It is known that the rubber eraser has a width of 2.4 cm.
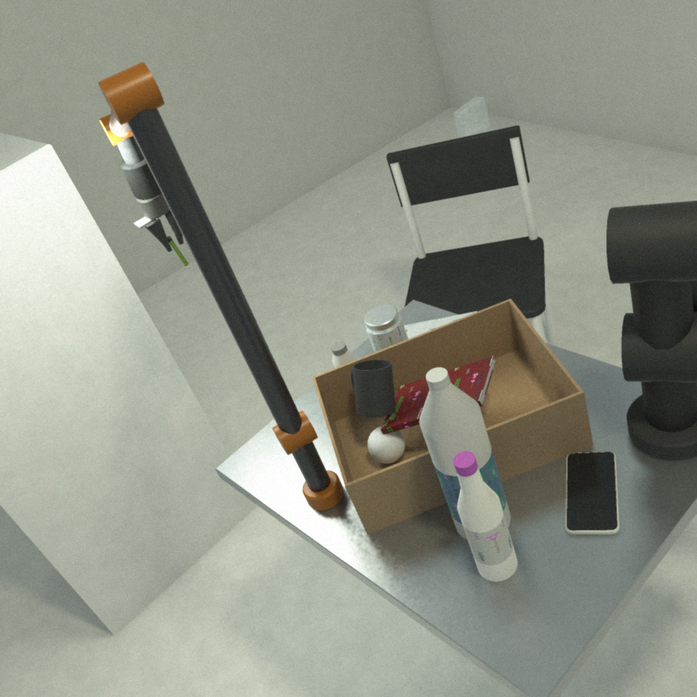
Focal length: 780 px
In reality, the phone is 7.5 cm wide.
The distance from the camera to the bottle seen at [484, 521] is 105.3 cm.
